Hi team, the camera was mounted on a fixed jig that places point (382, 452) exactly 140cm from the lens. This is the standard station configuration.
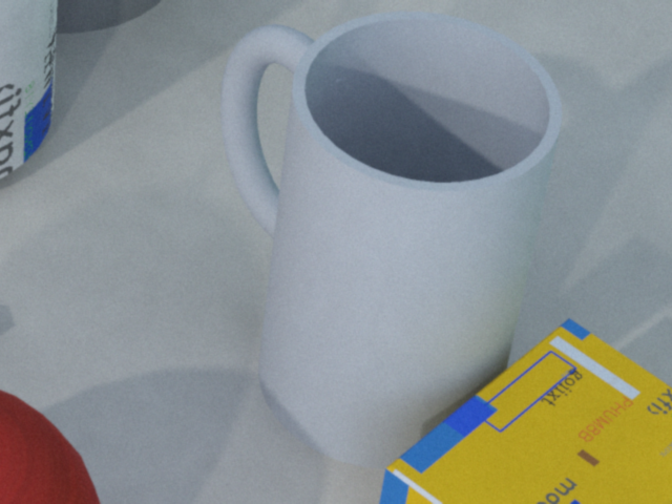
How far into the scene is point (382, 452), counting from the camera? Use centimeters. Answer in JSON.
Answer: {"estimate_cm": 140}
